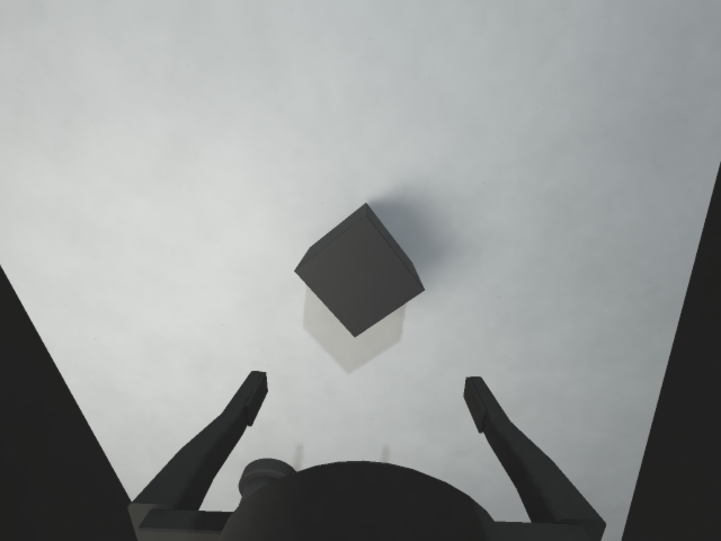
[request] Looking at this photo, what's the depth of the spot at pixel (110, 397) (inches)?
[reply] 16.9
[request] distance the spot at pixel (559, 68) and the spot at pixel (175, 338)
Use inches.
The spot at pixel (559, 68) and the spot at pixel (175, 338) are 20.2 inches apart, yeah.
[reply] 20.2
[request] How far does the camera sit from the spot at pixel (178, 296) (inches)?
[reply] 14.3
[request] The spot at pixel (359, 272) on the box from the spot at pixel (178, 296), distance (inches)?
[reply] 9.6
